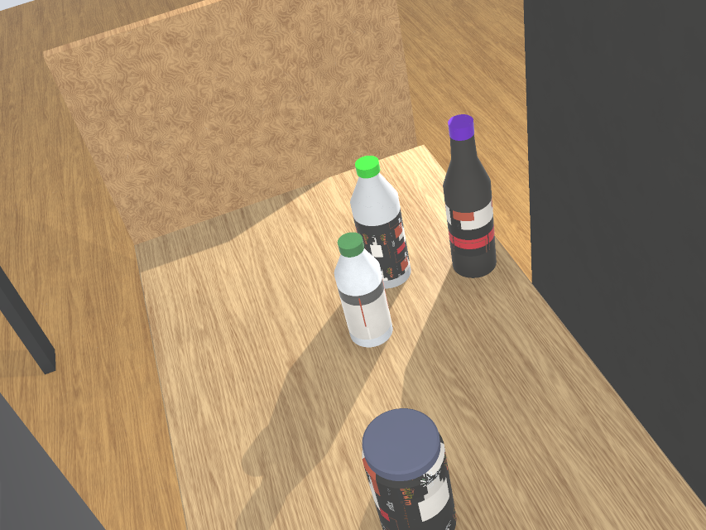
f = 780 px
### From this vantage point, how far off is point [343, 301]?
Looks like 96.2 cm.

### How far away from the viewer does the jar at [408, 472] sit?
Roughly 69.2 cm from the viewpoint.

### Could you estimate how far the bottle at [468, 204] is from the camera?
Roughly 97.7 cm from the viewpoint.

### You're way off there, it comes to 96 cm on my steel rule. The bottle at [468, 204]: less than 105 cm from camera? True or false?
true

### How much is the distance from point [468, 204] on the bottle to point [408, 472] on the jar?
It comes to 38.9 cm.

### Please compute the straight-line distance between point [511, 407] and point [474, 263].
It comes to 21.6 cm.

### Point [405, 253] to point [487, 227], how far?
Straight line: 11.6 cm.

